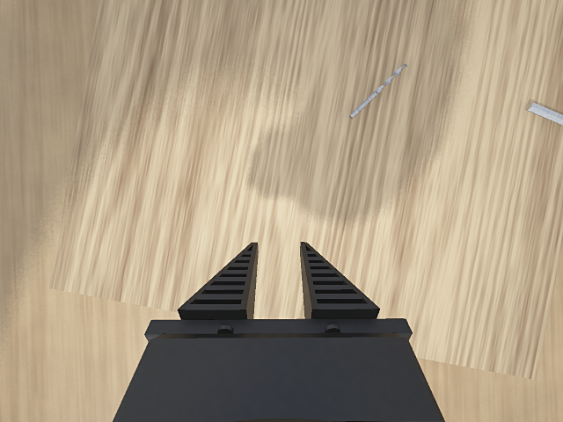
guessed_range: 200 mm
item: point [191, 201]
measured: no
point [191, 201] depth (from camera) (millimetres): 160
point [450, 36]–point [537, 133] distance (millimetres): 84
